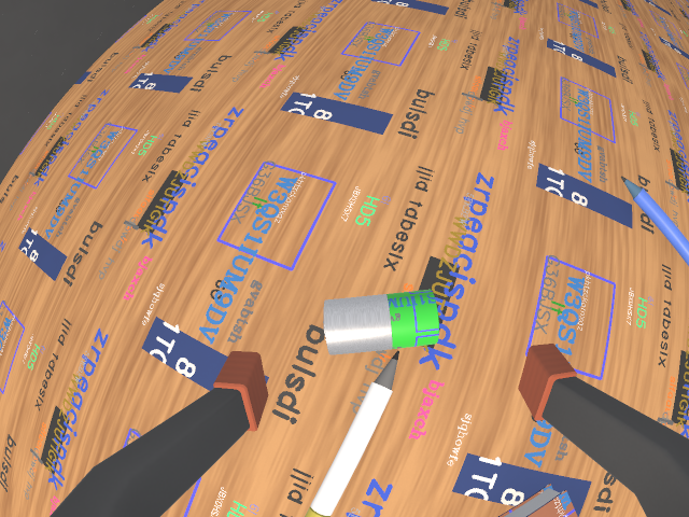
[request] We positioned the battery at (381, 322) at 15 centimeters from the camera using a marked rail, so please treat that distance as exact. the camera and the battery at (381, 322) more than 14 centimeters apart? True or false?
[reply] true
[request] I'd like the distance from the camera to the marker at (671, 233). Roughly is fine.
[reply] 17 centimeters
